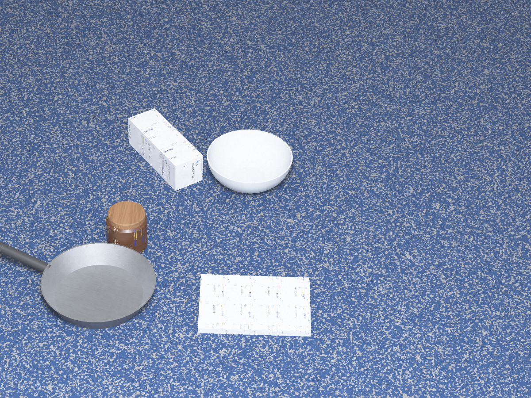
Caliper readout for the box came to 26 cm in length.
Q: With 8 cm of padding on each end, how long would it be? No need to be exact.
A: 42 cm.
